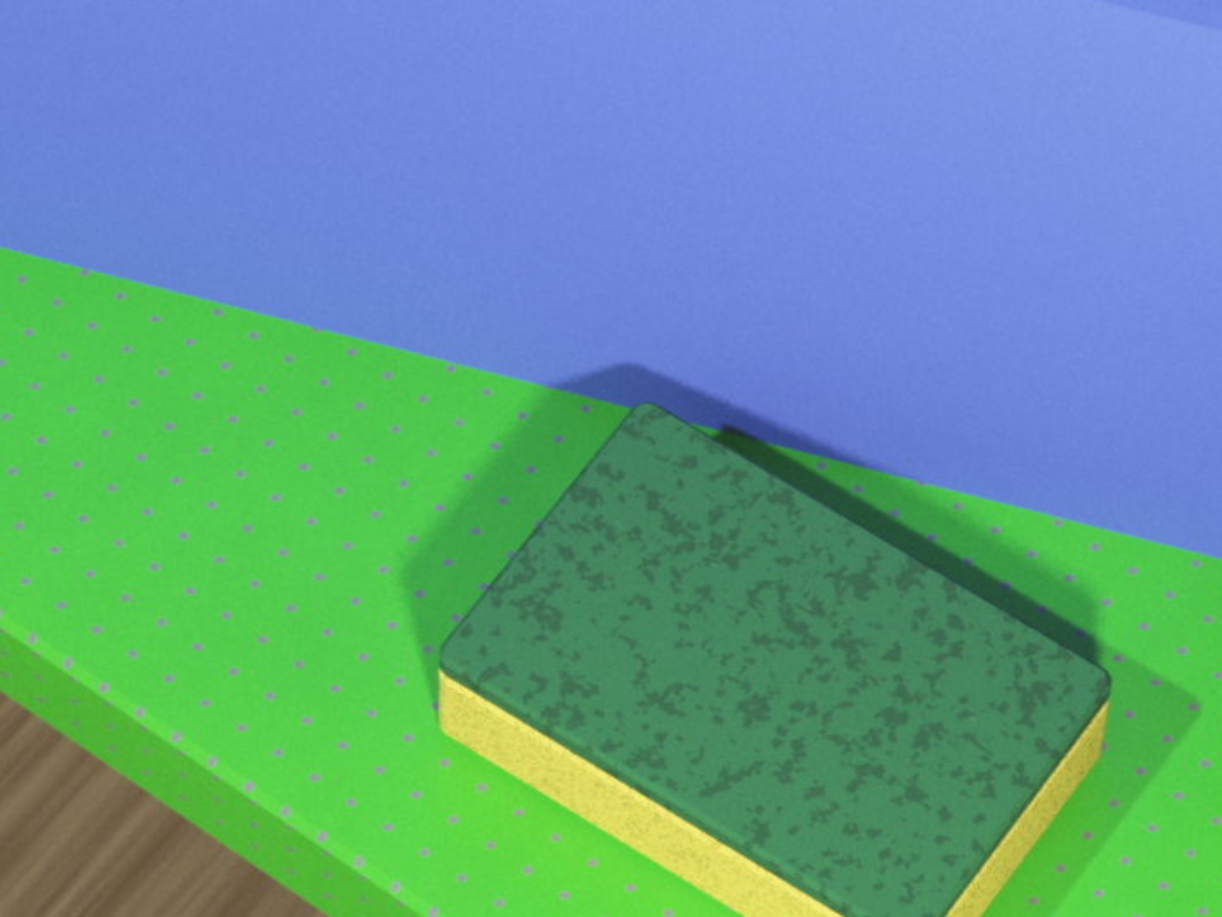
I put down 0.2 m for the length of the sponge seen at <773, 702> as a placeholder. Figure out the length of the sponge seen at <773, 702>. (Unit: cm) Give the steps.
Distance ≈ 137.0 cm
Opposite edges: (520, 546), (1025, 854)
Apparent size = √((1025 - 520)² + (854 - 546)²) = 592 px
Focal length ≈ 7410 px
Physical size = distance × apparent size / focal length = 137.0 × 592 / 7410 = 10.9 cm
